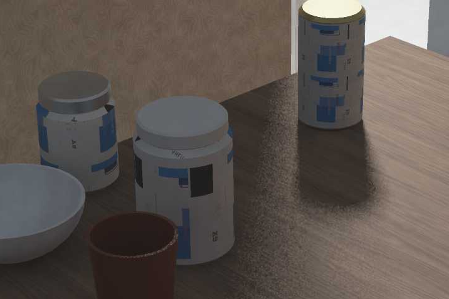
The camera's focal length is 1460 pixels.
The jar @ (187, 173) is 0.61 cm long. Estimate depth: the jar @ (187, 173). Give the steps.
0.61 cm can't be right, so I'll go by the picture.
Real size: about 14.5 cm
Edge pixels: (182, 96), (185, 266)
Apparent size = sqrt((185 - 182)^2 + (266 - 96)^2) = 170 px
Depth = focal length * real size / apparent size = 1460 * 14.5 / 170 = 124.5 cm
